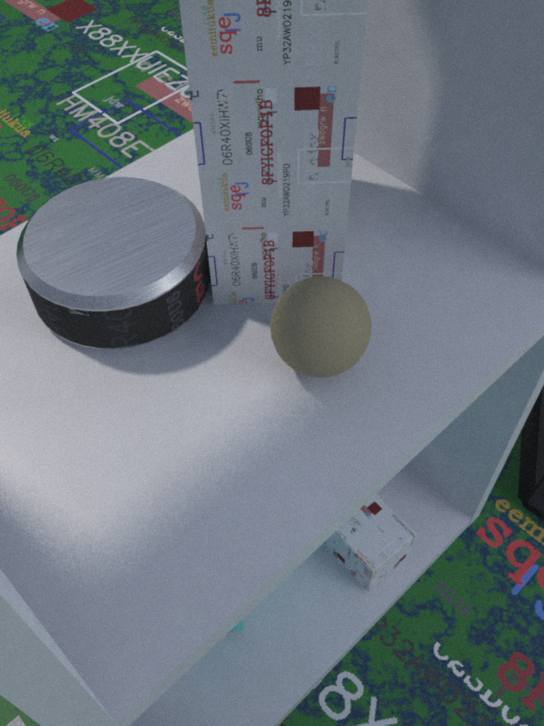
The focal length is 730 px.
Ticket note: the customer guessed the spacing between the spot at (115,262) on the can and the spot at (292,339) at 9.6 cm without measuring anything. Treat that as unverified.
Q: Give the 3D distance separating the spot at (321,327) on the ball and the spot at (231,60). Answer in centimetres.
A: 10.3 cm.
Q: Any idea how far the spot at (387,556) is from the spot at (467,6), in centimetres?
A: 34 cm.
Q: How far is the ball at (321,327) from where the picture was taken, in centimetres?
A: 28.8 cm.
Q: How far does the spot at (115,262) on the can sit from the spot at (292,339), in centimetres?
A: 8.6 cm.
